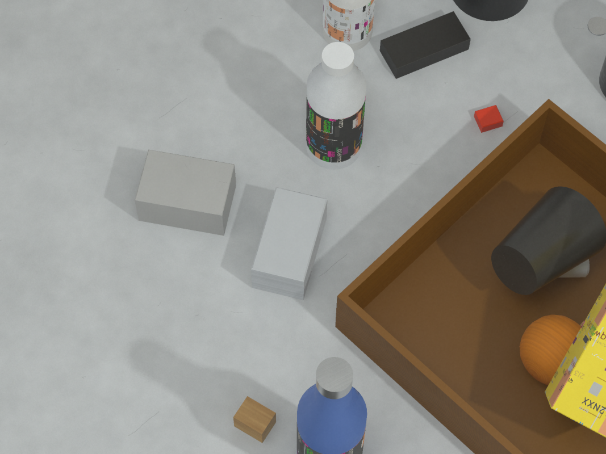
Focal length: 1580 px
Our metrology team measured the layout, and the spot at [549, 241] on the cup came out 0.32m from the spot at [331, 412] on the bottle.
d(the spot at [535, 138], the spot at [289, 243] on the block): 0.31m.
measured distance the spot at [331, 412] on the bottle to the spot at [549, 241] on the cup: 0.32m.
